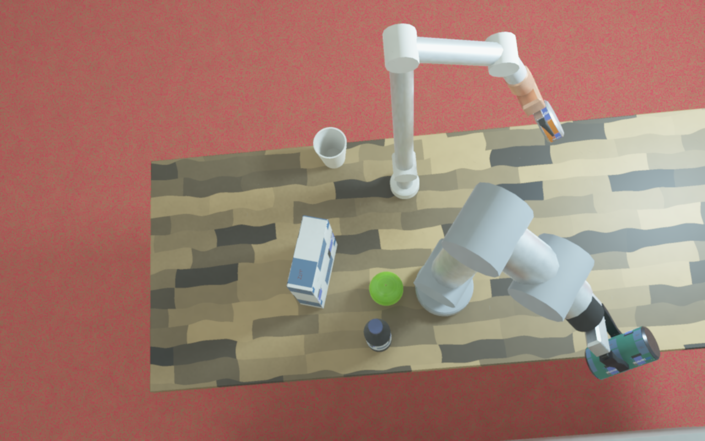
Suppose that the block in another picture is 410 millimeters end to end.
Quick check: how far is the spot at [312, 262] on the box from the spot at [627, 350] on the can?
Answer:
662 millimeters.
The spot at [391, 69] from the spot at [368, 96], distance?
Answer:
1519 millimeters.
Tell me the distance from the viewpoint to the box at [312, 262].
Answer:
1614 millimeters.
